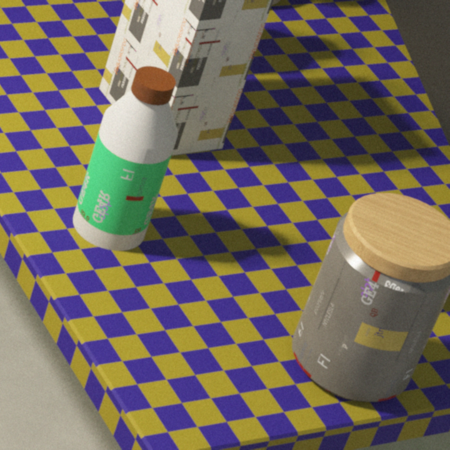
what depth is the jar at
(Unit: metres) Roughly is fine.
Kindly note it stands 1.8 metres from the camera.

1.8 metres

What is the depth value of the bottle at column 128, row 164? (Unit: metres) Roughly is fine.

1.9 metres

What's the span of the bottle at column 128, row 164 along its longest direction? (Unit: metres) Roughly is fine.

0.2 metres

